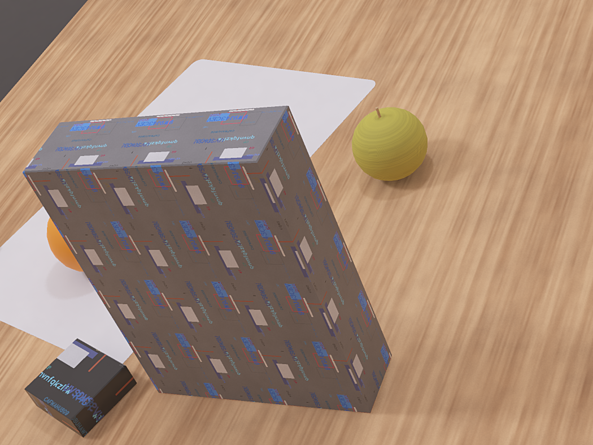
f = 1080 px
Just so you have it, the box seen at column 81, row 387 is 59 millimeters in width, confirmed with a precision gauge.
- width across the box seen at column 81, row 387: 59 millimeters
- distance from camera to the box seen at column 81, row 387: 781 millimeters
